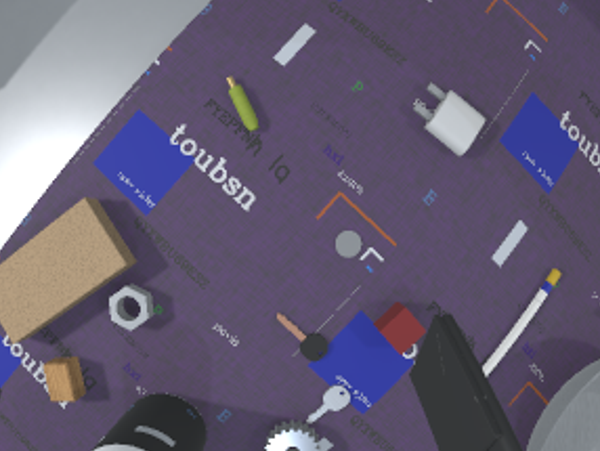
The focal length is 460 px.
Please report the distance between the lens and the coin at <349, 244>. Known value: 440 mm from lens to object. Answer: 440 mm
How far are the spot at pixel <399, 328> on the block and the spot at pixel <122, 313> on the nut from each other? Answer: about 268 mm
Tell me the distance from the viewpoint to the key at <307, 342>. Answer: about 437 mm
